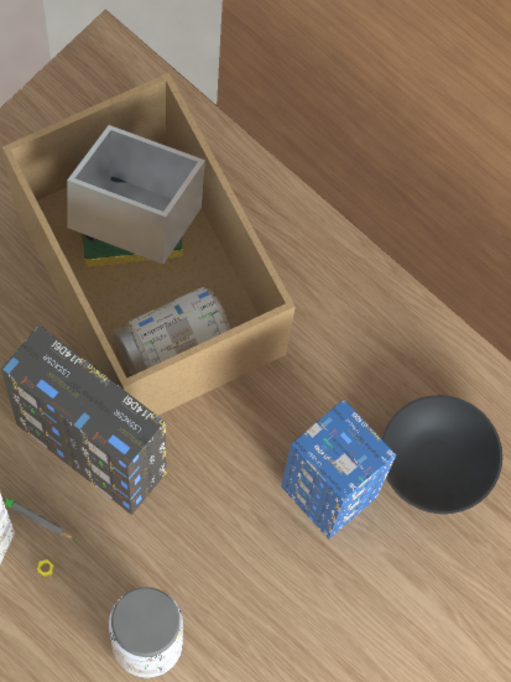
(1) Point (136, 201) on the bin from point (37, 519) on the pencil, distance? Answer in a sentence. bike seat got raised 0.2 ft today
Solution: A string stretched from point (136, 201) on the bin to point (37, 519) on the pencil would measure 1.2 ft.
